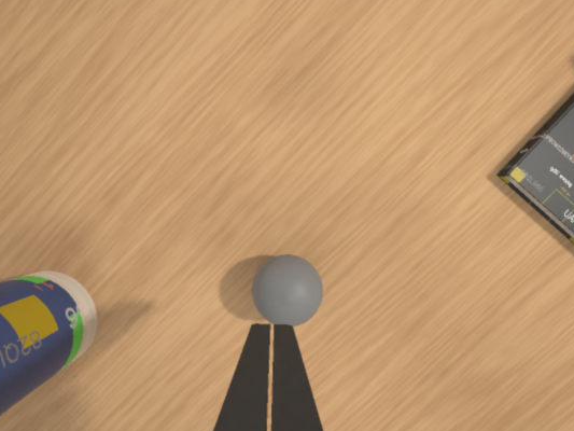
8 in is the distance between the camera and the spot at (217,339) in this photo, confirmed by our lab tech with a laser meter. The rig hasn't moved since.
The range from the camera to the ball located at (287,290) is 6 in.
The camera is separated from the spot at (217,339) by 8 in.
